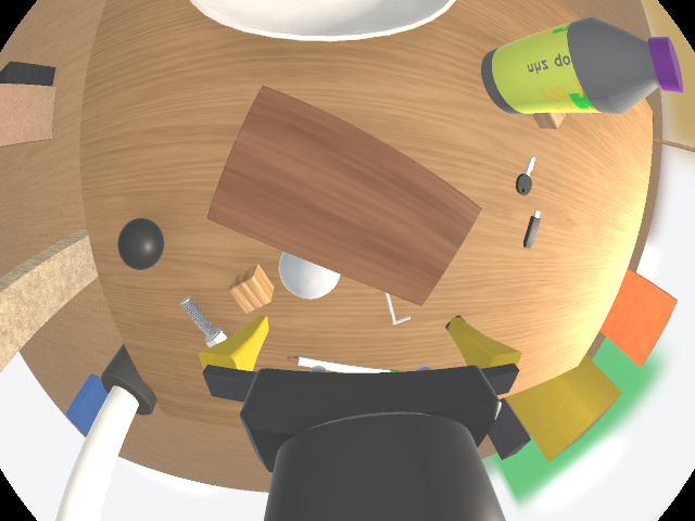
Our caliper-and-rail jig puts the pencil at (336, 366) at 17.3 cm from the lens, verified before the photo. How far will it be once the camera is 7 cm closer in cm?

10.3 cm

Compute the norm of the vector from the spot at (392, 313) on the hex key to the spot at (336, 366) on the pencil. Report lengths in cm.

About 5.8 cm

